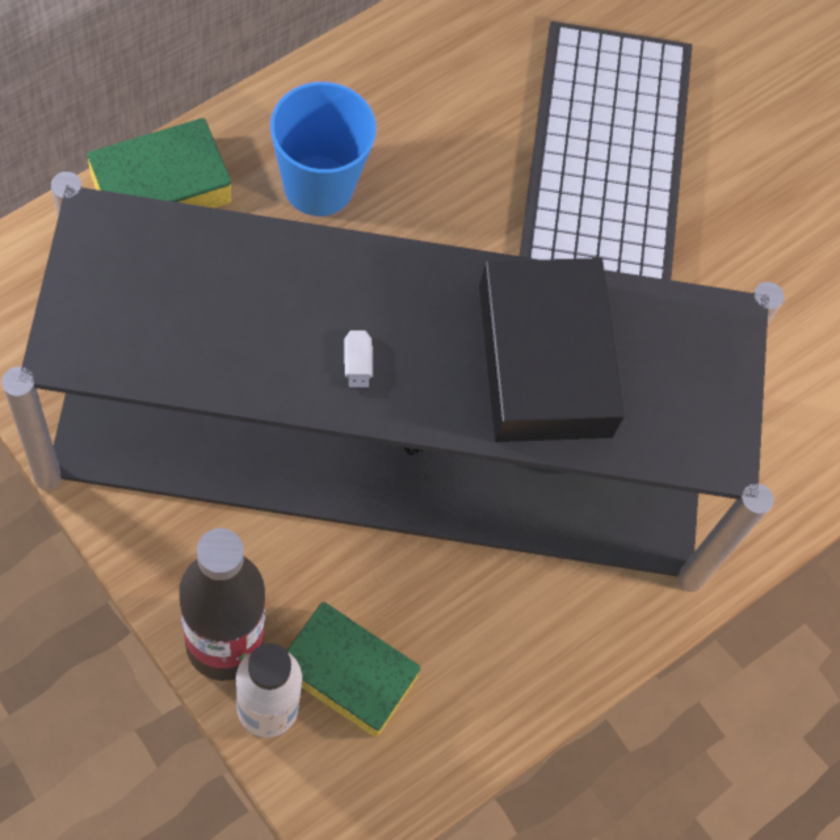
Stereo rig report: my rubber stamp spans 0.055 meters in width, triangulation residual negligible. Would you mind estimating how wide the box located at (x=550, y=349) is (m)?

Roughly 0.088 meters.

